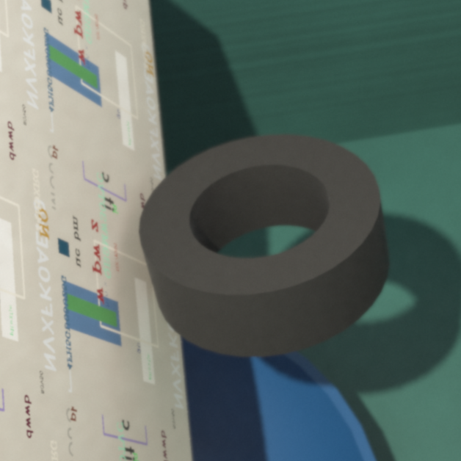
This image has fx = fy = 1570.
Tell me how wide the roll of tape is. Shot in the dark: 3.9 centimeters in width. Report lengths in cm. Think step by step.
Distance from the camera ≈ 34.5 cm
Edges: (150, 274), (383, 216)
Size in the image = sqrt((383 - 150)^2 + (274 - 216)^2) = 240 px
Physical size = distance from the camera * size in the image / focal length = 34.5 * 240 / 1570 = 5.3 cm
